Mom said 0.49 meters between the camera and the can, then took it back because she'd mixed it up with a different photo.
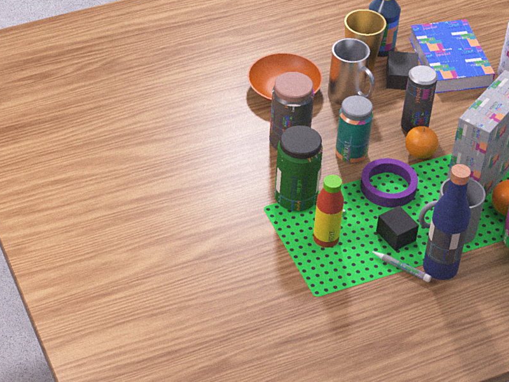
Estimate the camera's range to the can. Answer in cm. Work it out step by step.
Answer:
Real size ≈ 12.1 cm
Endpoints: (414, 127), (424, 65)
Size in the image = √((424 - 414)² + (127 - 65)²) = 63 px
Focal length ≈ 1290 px
Depth = focal length × real size / size in the image = 1290 × 12.1 / 63 = 247.8 cm
